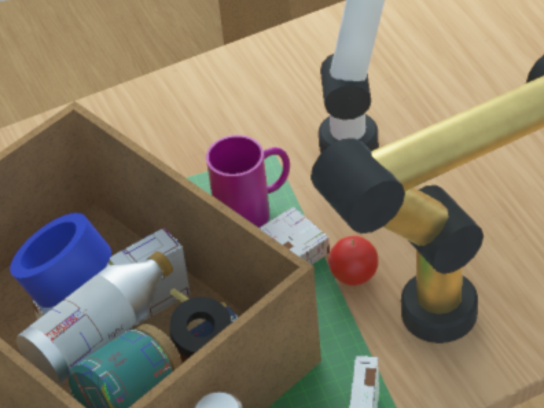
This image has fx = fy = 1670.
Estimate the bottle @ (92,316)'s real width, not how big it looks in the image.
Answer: About 7 cm across.
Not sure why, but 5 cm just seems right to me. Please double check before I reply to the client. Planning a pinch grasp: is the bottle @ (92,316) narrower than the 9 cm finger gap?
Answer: yes
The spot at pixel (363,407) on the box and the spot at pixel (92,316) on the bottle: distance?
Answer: Around 31 cm.
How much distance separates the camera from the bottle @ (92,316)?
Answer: Close to 179 cm.
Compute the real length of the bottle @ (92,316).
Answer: My estimate is 19 cm.
